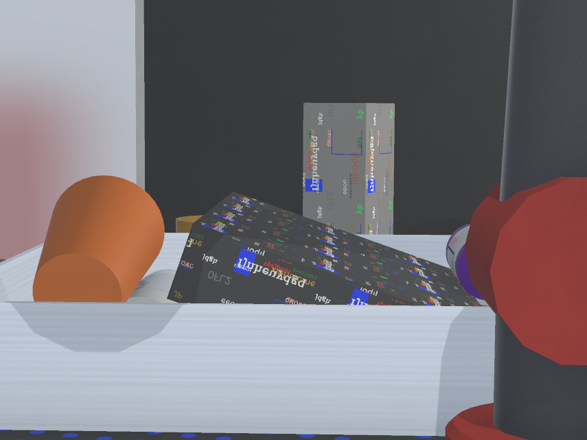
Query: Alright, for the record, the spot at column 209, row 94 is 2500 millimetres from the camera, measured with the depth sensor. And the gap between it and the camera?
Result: 2500 millimetres
